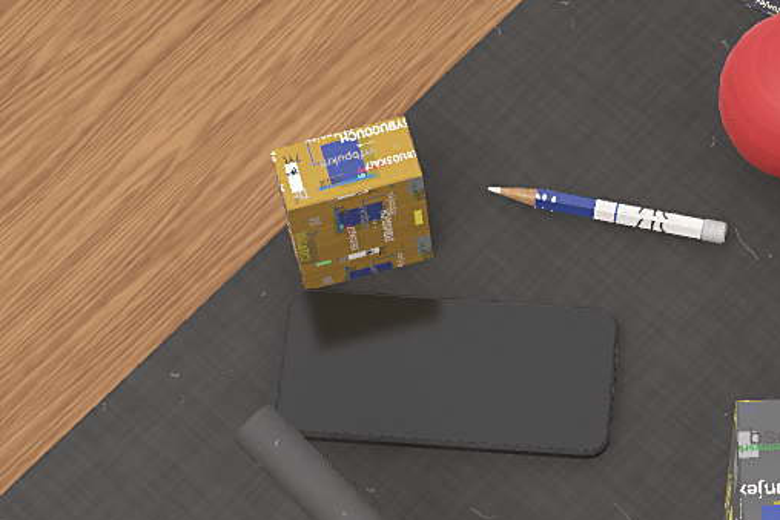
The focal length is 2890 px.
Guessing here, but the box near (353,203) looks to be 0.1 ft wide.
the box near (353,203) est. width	0.2 ft
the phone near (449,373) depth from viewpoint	4.4 ft
